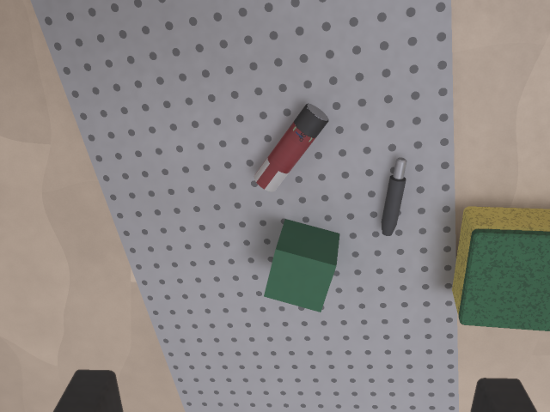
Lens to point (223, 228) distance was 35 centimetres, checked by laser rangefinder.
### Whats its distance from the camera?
35 centimetres.

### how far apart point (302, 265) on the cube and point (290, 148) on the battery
7.5 centimetres.

